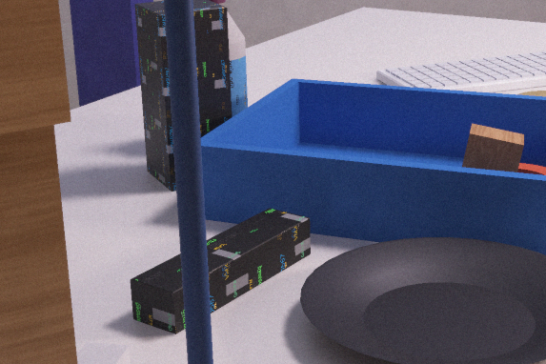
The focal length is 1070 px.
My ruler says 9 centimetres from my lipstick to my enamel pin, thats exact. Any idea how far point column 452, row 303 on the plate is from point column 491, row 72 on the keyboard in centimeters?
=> 68.8
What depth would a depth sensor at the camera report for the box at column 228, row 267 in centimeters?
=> 84.9
